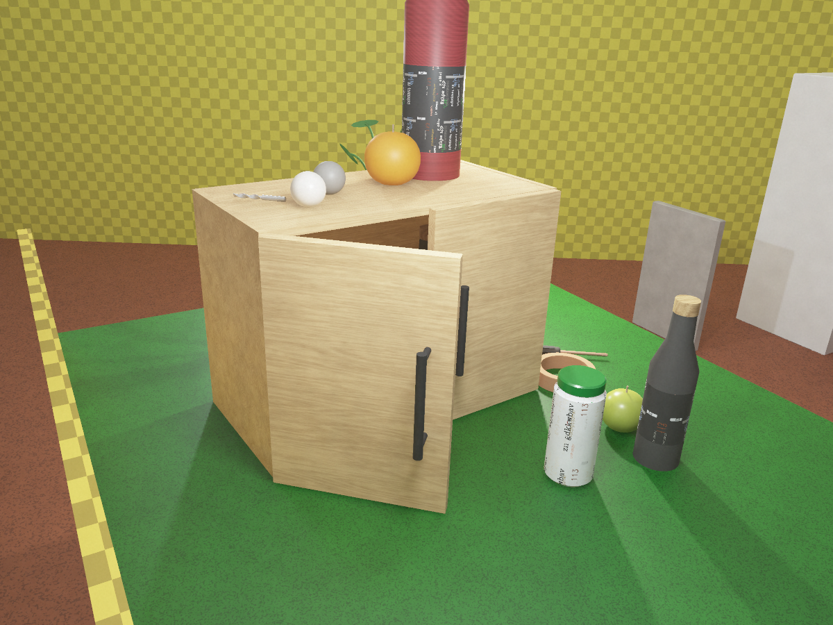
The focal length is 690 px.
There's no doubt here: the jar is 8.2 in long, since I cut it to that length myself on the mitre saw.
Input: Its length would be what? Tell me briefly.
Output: 8.2 in end to end.
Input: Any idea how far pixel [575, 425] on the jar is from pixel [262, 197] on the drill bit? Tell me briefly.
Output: 25.6 in
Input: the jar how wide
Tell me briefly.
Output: 3.2 in
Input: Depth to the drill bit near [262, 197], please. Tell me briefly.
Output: 46.4 in.
